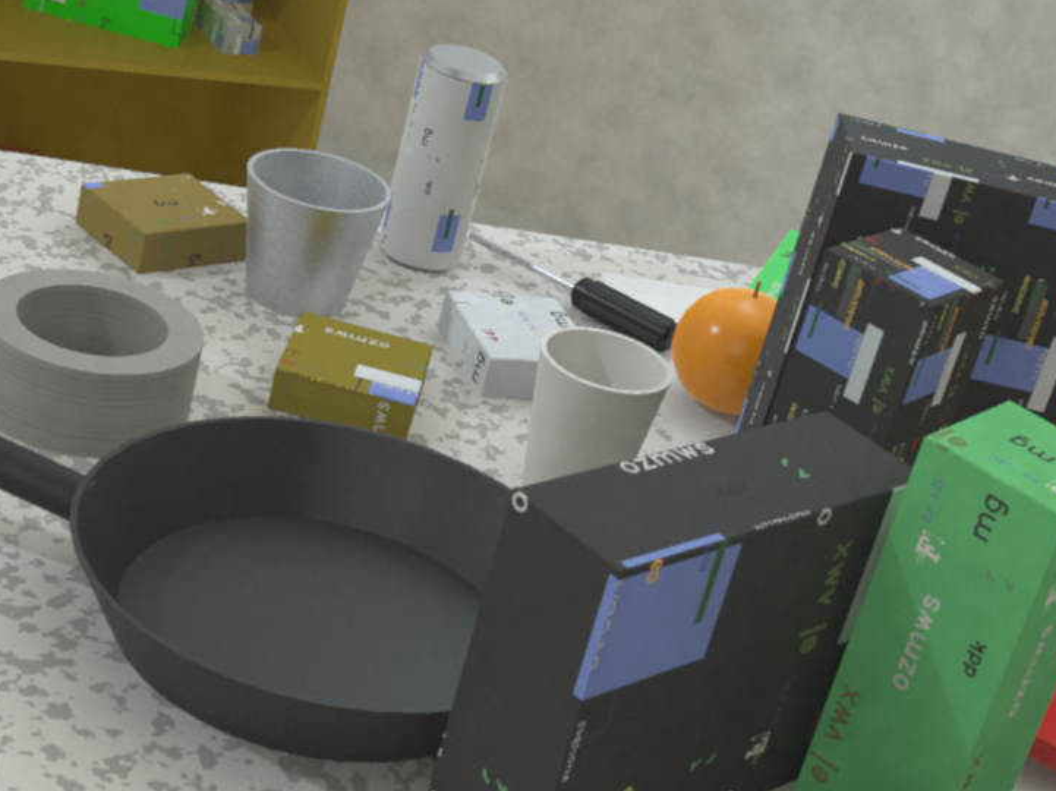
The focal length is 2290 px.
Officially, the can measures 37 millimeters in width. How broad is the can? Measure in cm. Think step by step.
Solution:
True span ≈ 3.7 cm (your figure)
There's nothing to calculate: the width is 3.7 cm.
